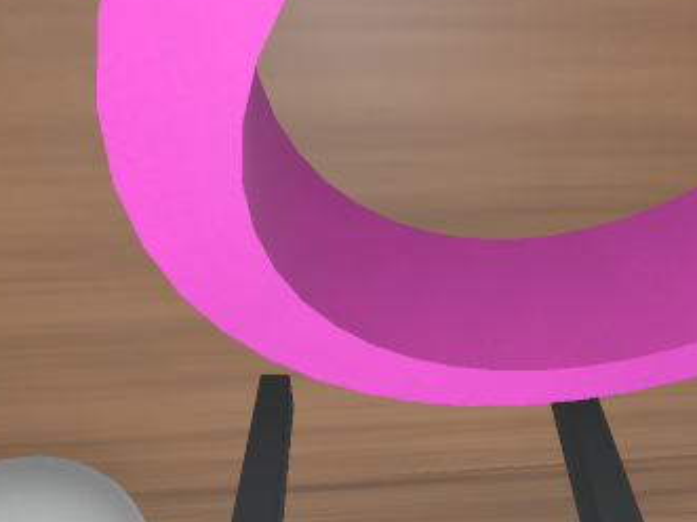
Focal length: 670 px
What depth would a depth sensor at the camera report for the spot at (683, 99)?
The camera sees the spot at (683, 99) at a depth of 86 mm.
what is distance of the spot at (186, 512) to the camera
The spot at (186, 512) has a depth from the camera of 210 mm.
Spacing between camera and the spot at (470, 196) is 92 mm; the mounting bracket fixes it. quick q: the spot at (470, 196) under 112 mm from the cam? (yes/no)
Yes.
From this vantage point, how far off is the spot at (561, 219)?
The camera sees the spot at (561, 219) at a depth of 97 mm.
